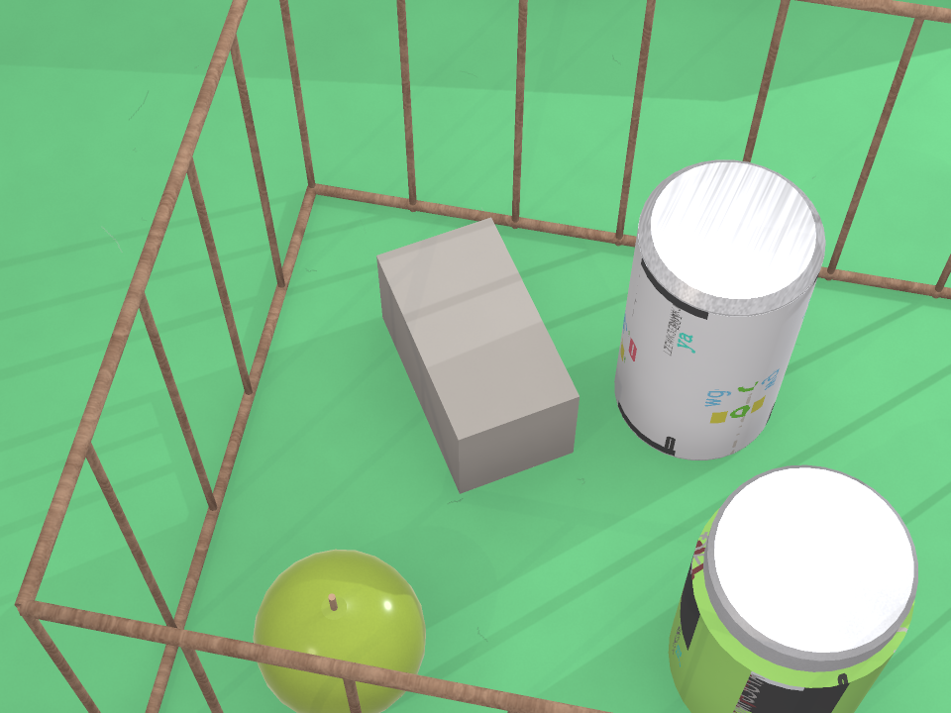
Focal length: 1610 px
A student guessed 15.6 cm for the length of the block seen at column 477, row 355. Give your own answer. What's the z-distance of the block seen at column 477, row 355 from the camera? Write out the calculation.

Physical size: about 10.1 cm
Opposite edges: (429, 238), (529, 468)
Size in the image = sqrt((529 - 429)^2 + (468 - 238)^2) = 251 px
Distance from the camera = focal length * physical size / size in the image = 1610 * 10.1 / 251 = 64.8 cm
